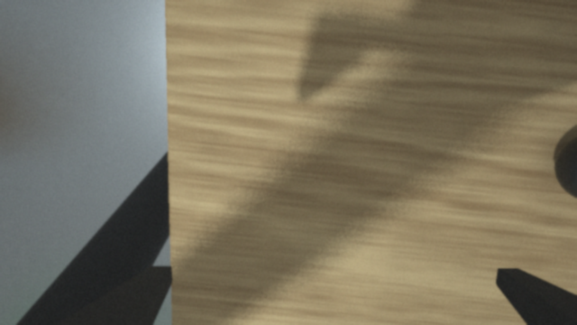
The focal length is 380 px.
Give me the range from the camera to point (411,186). 243mm
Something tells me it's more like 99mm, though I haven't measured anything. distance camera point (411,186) 243mm
